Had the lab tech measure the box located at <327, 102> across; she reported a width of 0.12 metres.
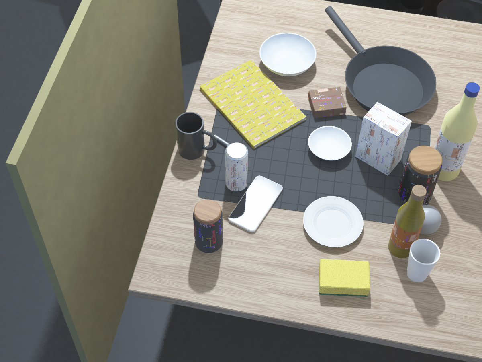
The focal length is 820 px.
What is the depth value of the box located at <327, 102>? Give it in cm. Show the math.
Real size: about 12.0 cm (from the question)
Endpoints: (310, 104), (344, 100)
Apparent size = sqrt((344 - 310)^2 + (104 - 100)^2) = 34 px
Depth = focal length * real size / apparent size = 820 * 12.0 / 34 = 289.4 cm
